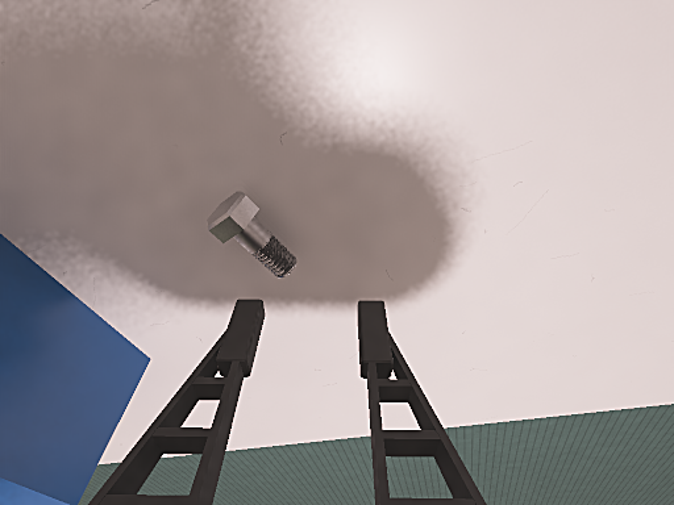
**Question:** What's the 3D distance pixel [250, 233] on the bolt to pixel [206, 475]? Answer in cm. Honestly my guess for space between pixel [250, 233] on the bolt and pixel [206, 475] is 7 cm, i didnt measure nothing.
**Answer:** 6

